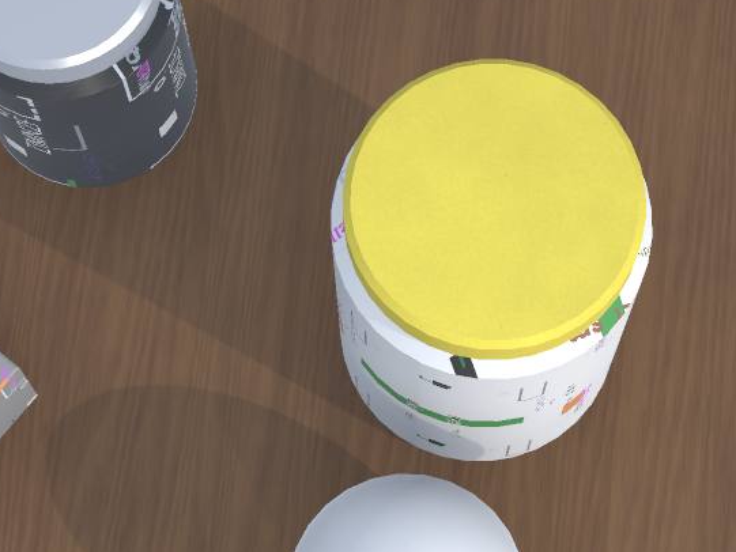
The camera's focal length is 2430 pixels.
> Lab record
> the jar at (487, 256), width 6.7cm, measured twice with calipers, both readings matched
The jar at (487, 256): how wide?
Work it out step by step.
Real size ≈ 6.7 cm (as stated)
No estimate is needed, so the answer is 6.7 cm.
